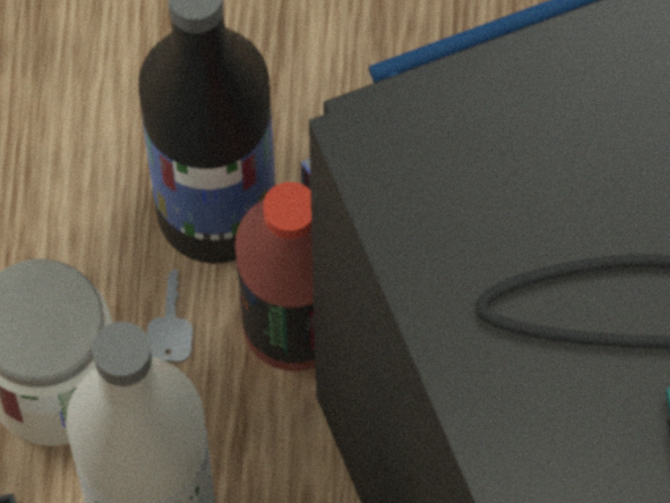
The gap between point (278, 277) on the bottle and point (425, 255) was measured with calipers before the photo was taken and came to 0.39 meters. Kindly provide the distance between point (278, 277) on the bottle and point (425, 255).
0.39 meters
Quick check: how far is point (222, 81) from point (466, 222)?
approx. 0.37 meters
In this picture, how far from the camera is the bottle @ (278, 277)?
approx. 2.37 meters
